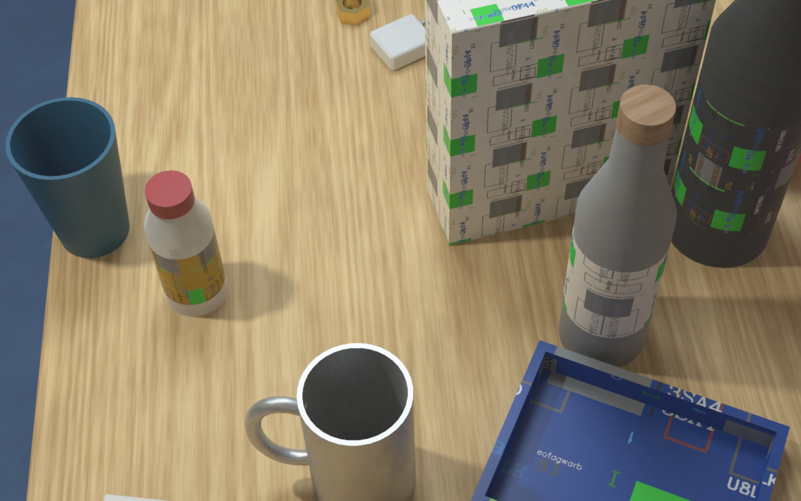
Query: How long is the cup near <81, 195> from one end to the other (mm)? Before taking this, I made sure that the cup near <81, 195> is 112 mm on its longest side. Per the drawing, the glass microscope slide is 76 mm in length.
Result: 112
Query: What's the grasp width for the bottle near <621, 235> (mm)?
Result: 56
